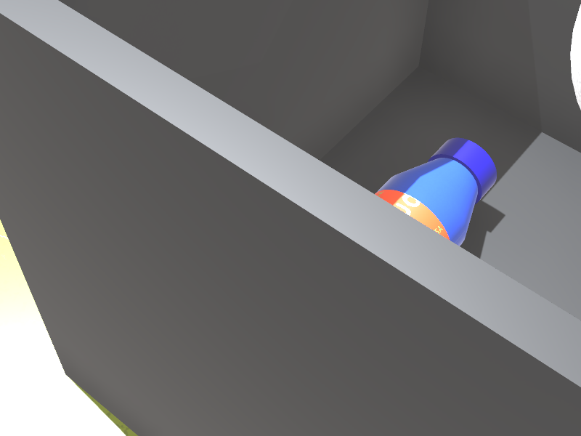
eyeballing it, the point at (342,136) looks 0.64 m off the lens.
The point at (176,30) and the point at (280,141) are 0.144 m apart.
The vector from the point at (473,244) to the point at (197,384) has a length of 0.194 m.
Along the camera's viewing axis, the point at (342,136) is 0.464 m out.
